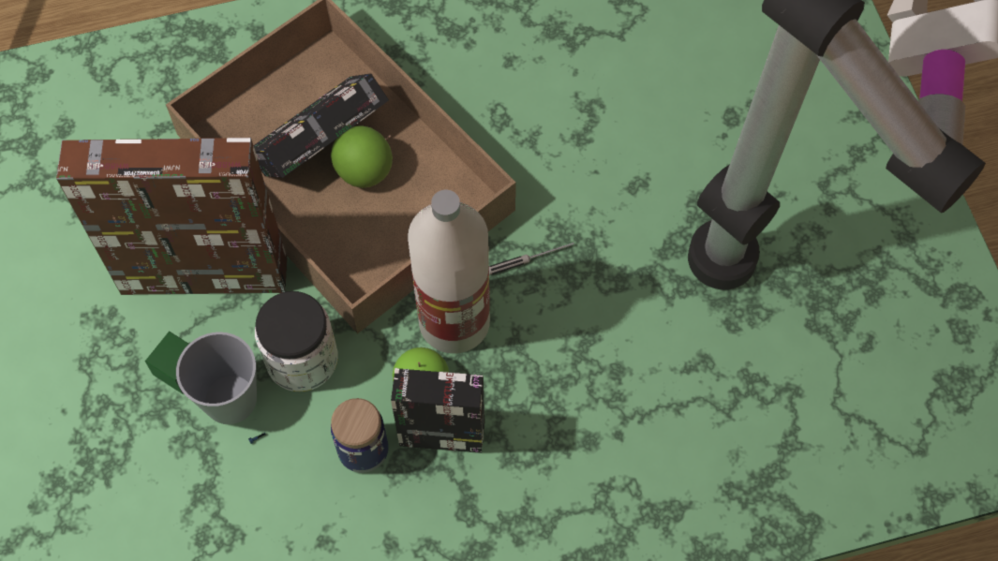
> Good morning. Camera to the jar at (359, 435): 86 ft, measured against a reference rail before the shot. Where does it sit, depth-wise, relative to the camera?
Roughly 5.4 ft. The 86 ft figure must have the wrong number or unit.
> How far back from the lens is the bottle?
~5.3 ft
